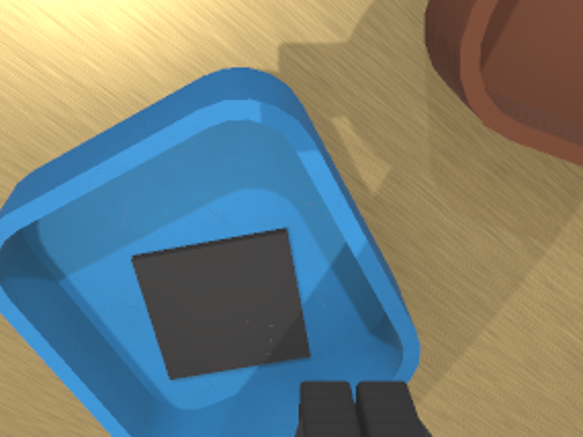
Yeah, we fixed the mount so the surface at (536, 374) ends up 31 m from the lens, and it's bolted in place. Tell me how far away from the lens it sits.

31 m can't be right. It looks like about 30.8 centimetres.

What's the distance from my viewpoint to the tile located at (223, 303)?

Approximately 26.8 centimetres

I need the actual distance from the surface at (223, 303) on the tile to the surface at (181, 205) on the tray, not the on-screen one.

Approximately 4.4 centimetres

